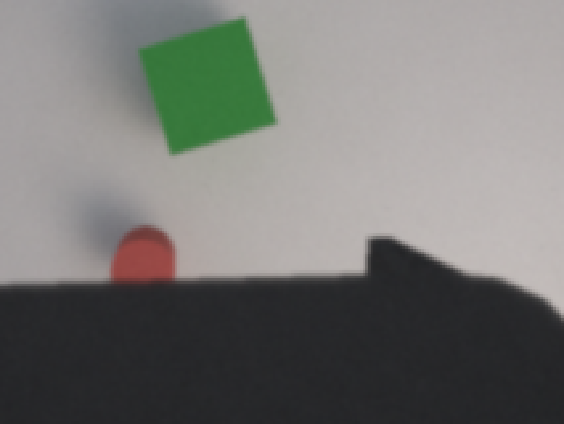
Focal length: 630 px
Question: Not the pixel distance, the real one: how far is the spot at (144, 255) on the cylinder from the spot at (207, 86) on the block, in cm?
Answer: Approx. 7.2 cm.

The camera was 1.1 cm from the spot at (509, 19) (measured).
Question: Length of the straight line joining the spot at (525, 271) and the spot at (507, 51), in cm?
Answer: Approx. 9.3 cm.

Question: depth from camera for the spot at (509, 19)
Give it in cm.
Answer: That 1.1 cm doesn't fit this picture. I'd estimate 27.1 cm.

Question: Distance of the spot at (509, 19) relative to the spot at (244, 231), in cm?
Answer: Approx. 14 cm.

